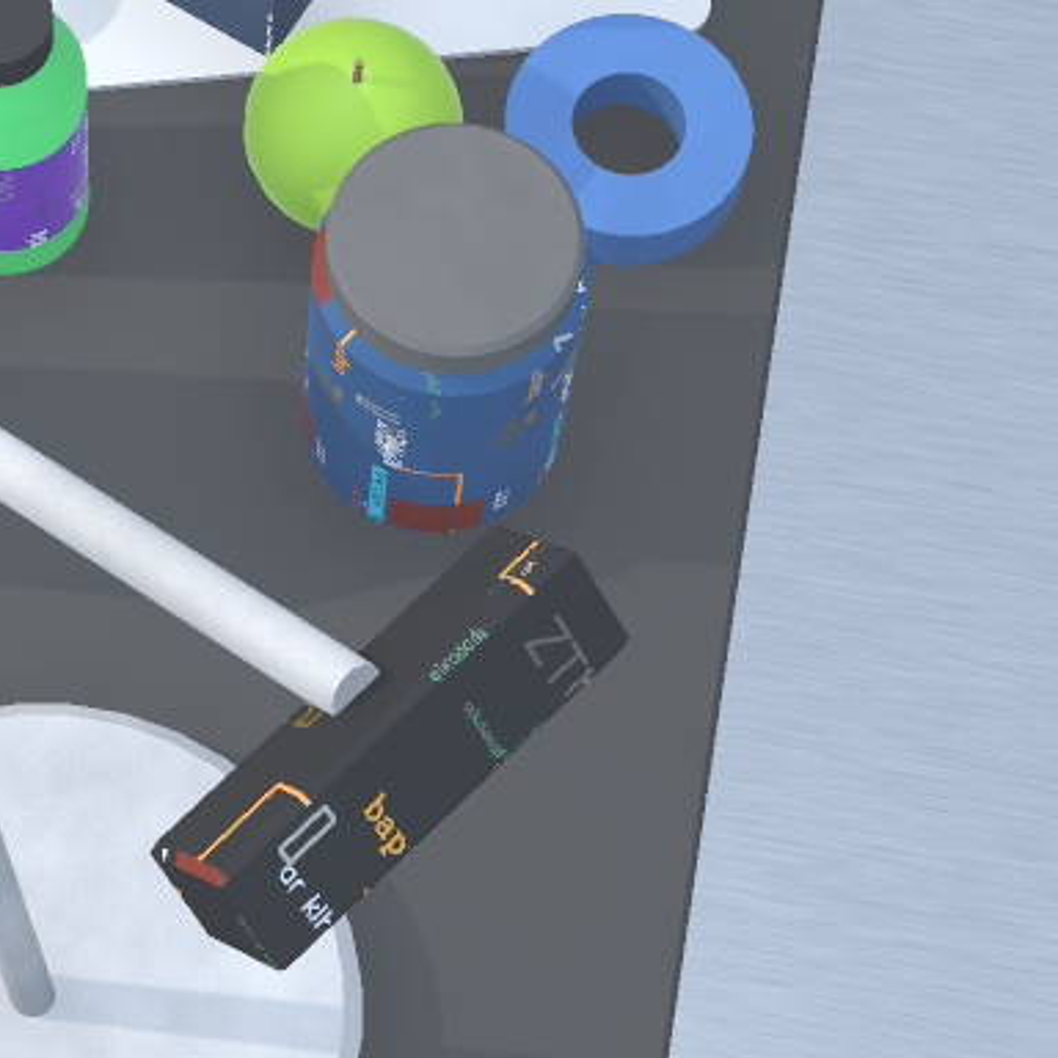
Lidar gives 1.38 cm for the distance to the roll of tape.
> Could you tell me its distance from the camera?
1.38 cm can't be right. It looks like about 1.38 metres.
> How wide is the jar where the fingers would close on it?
0.07 metres
